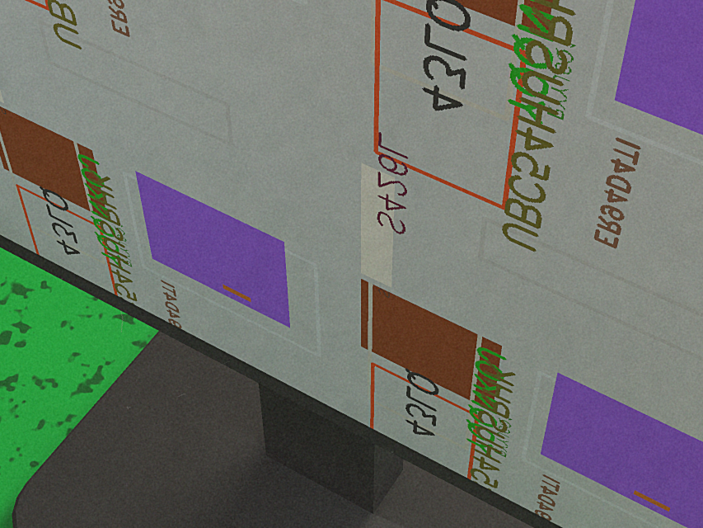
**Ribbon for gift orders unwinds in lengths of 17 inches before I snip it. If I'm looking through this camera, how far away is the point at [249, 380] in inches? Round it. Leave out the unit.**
23

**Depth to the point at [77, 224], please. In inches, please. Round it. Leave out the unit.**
20

